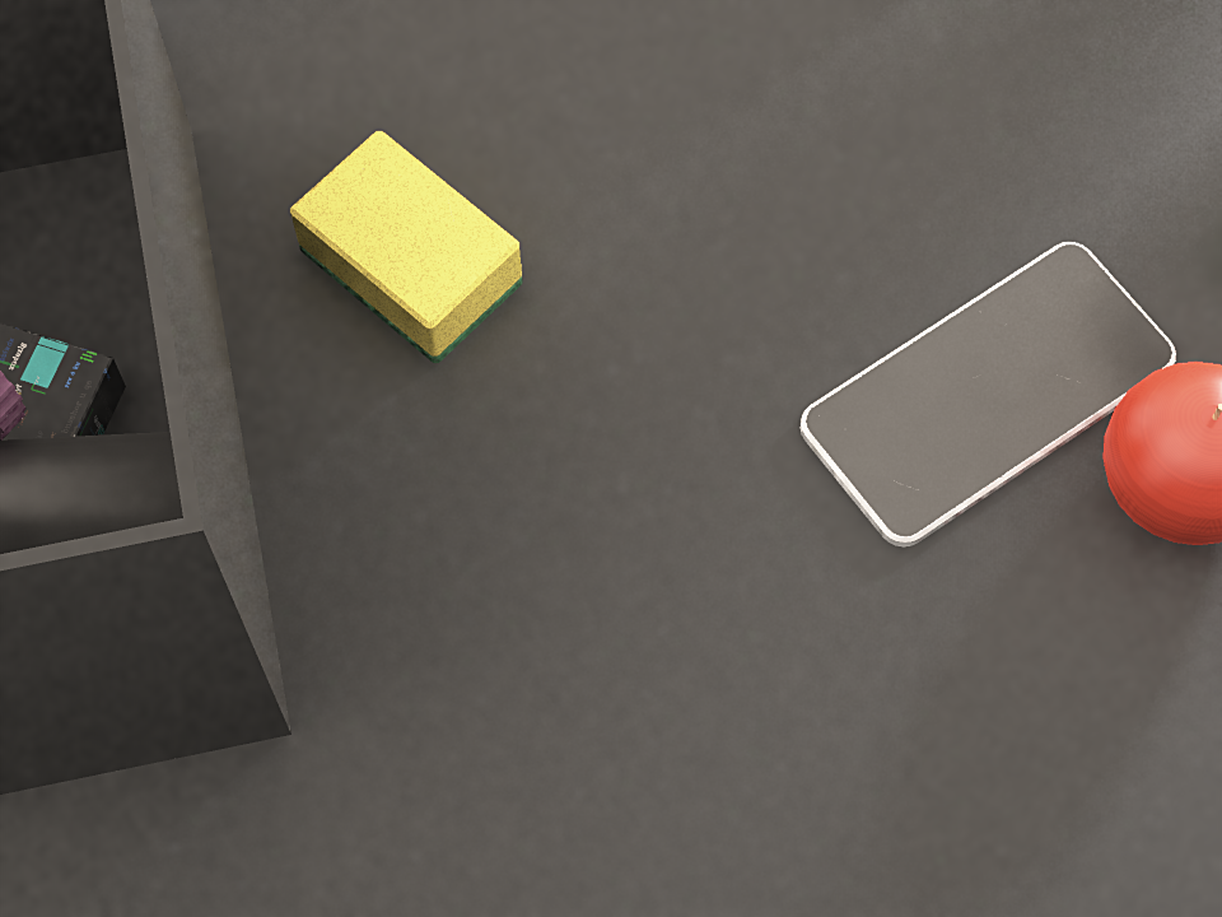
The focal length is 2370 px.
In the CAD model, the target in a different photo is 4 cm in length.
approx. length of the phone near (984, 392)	15.8 cm
